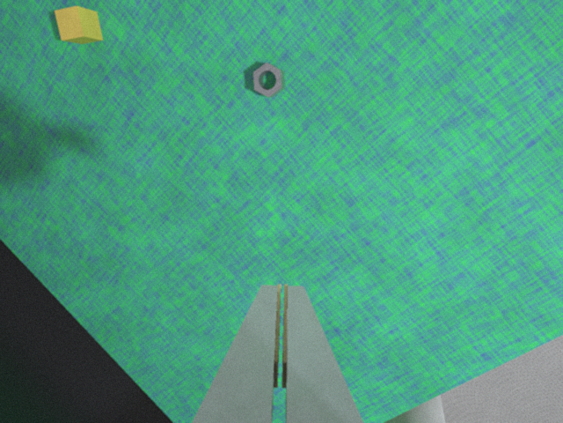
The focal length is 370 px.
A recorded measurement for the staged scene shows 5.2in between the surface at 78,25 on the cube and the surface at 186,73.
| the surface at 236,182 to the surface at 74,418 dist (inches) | 20.3 |
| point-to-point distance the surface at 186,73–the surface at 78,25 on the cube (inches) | 5.2 |
